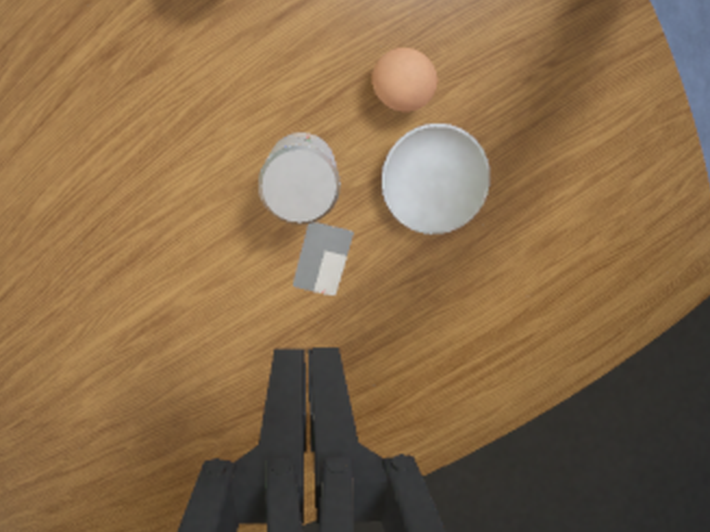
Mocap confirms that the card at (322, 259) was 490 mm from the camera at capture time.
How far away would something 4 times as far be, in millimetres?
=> 1960 mm
